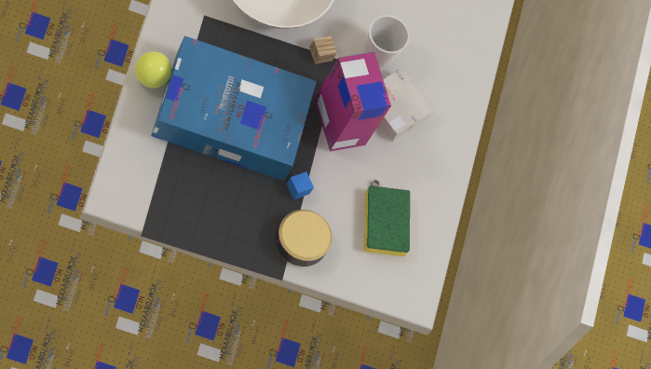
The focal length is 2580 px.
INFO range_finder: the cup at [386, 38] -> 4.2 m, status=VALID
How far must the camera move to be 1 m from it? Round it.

3.2 m

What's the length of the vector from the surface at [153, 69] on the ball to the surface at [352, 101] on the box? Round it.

0.3 m

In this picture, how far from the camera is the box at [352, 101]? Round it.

4 m

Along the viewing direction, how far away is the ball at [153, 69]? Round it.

4 m

